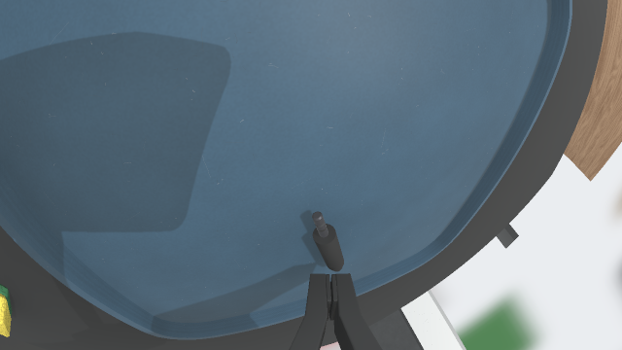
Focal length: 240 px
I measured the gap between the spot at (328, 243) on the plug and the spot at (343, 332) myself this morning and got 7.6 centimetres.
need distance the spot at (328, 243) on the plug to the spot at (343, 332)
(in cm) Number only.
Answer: 7.6
